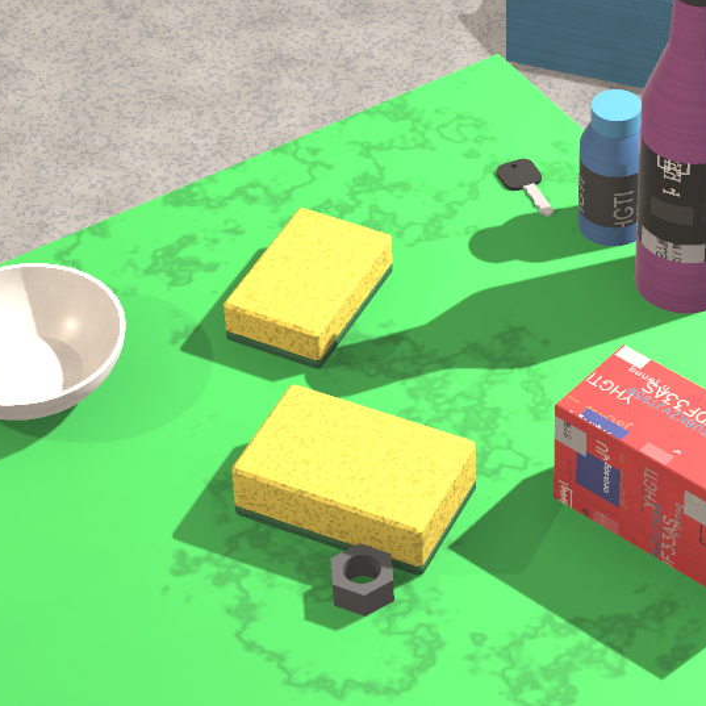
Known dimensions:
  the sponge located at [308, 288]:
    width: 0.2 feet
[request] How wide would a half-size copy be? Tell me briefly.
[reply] That would be 0.1 feet.
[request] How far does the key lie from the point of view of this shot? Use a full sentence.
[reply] In camera coordinates, the key has a depth of 5 feet.
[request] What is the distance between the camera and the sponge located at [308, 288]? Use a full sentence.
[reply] The camera is separated from the sponge located at [308, 288] by 4.7 feet.
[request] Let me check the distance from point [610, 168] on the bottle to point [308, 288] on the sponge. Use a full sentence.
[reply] A straight line from point [610, 168] on the bottle to point [308, 288] on the sponge would be 0.6 feet long.
